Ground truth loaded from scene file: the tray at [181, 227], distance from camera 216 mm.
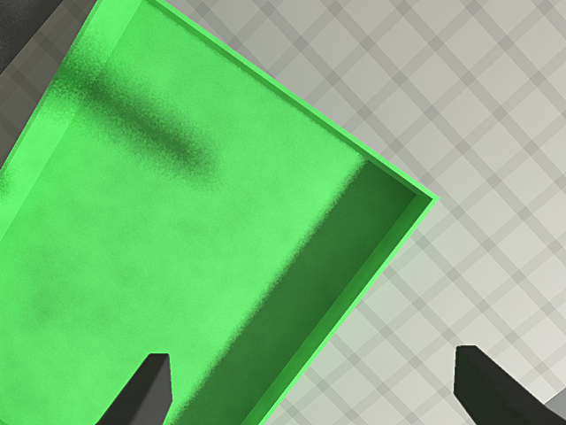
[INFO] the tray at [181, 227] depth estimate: 216 mm
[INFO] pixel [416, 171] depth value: 207 mm
